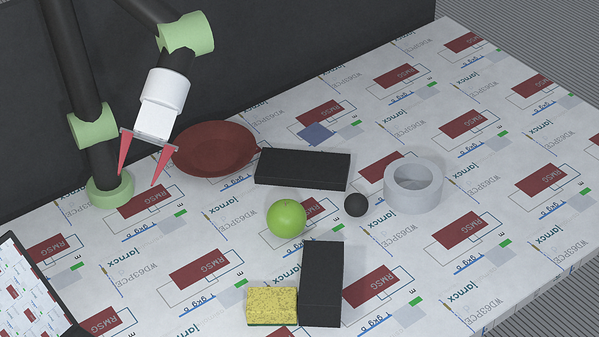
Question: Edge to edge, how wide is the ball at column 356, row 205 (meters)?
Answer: 0.05m

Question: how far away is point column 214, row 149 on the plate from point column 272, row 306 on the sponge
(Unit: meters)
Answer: 0.47m

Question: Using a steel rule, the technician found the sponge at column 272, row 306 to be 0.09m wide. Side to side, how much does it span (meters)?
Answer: 0.09m

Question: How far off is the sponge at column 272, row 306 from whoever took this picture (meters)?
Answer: 1.45m

